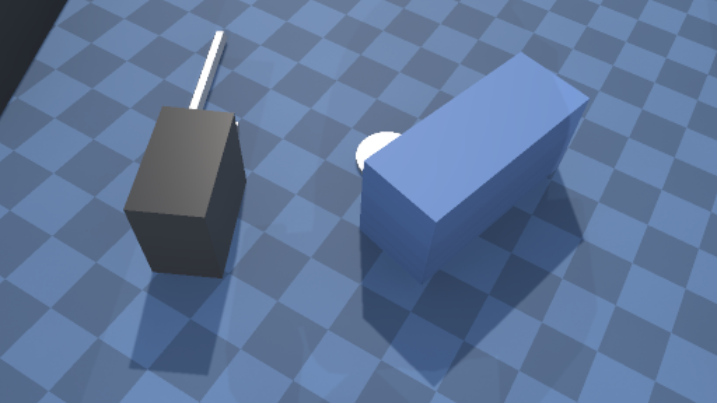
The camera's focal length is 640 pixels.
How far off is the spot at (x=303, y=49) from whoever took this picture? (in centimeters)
27.1 cm
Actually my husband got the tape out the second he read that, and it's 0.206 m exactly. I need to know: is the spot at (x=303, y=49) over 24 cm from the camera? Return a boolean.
false
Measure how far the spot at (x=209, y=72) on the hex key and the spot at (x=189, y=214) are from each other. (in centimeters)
7.2 cm
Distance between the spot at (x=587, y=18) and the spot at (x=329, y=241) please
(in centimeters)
12.9 cm
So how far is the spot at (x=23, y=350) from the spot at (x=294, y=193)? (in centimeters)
7.3 cm
